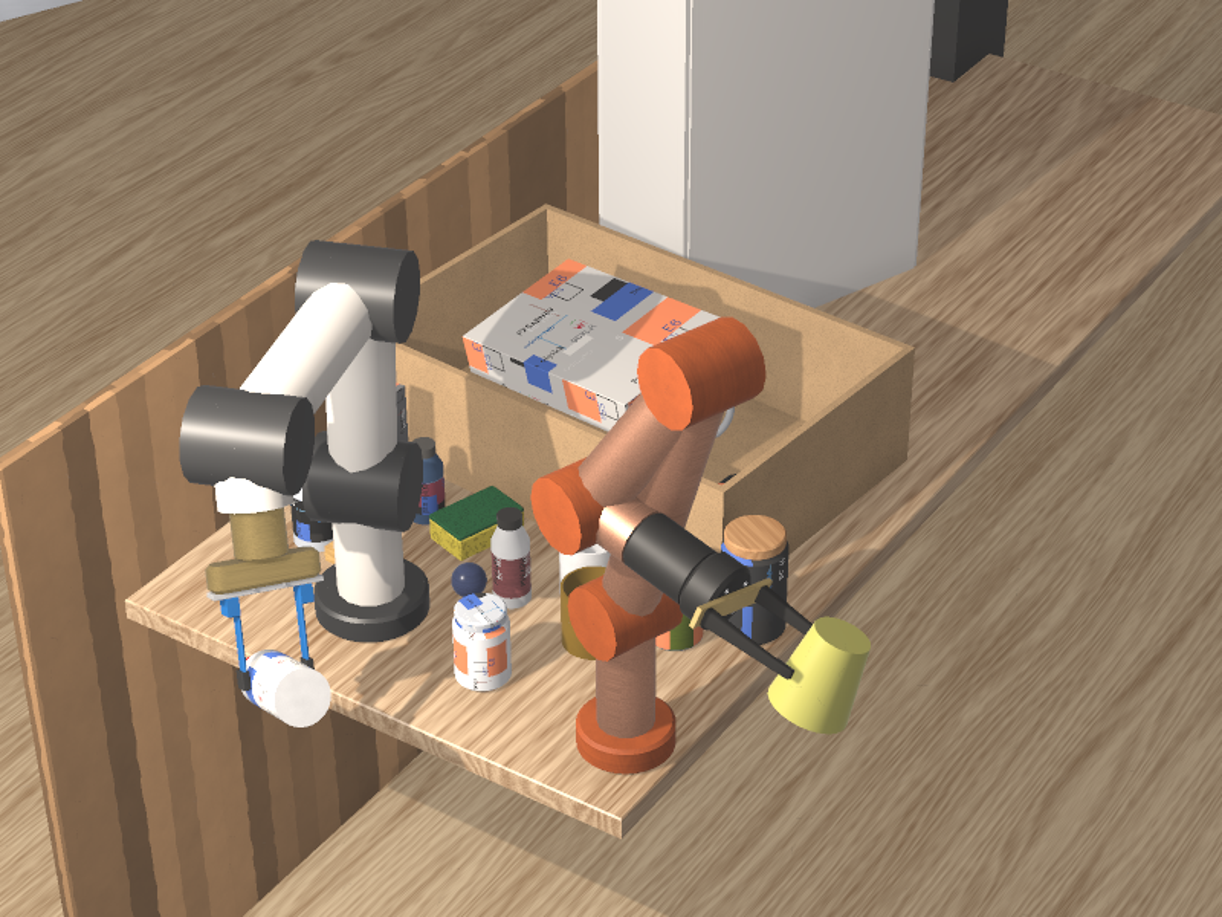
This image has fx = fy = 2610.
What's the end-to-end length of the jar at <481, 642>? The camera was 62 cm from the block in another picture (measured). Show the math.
Distance ≈ 295.8 cm
Edge pixels: (479, 593), (484, 691)
Size in the image = √((484 - 479)² + (691 - 593)²) = 98 px
Actual size = distance · size in the image / focal length = 295.8 · 98 / 2610 = 11.1 cm
